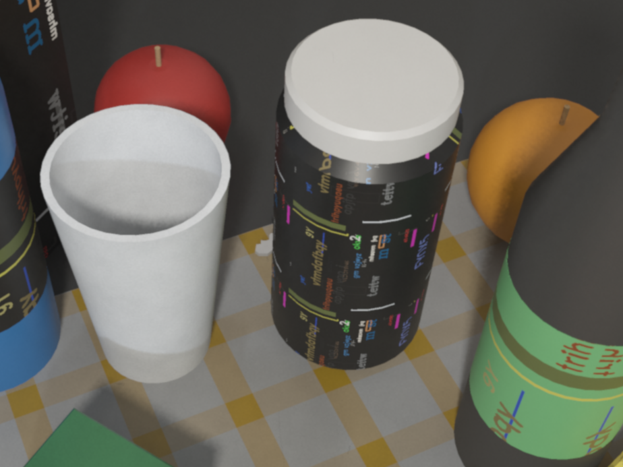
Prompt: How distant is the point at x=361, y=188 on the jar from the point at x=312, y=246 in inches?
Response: Approximately 1.6in.

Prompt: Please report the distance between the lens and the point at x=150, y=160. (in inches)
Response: Approximately 16.2in.

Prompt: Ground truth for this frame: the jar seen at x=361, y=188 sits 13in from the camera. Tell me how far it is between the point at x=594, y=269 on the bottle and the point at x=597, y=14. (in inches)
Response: Approximately 12.8in.

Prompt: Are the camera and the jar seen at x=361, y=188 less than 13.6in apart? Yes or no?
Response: Yes.

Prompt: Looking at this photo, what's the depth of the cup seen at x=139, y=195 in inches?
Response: Approximately 15.5in.

